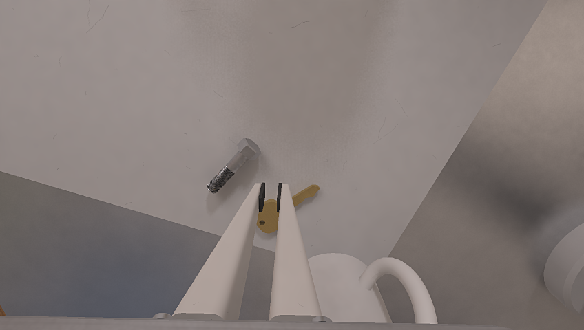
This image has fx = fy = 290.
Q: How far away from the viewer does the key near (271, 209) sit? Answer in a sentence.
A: The distance between the lens and the key near (271, 209) is 199 millimetres.
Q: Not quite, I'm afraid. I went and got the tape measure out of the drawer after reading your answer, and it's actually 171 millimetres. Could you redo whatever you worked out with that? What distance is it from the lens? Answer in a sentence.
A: The depth of the key near (271, 209) is 171 millimetres.
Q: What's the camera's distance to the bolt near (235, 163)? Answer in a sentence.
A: The distance between the lens and the bolt near (235, 163) is 154 millimetres.
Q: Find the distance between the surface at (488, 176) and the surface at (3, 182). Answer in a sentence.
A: The Euclidean distance from the surface at (488, 176) to the surface at (3, 182) measures 274 millimetres.
